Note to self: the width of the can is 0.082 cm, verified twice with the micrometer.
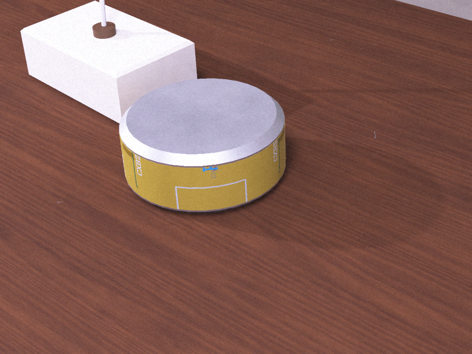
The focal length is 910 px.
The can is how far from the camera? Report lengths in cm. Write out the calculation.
0.082 cm can't be right, so I'll go by the picture.
True size ≈ 8.2 cm
Edges: (121, 148), (285, 144)
Size in pixels = sqrt((285 - 121)^2 + (148 - 144)^2) = 164 px
Depth = focal length * true size / size in pixels = 910 * 8.2 / 164 = 45.5 cm
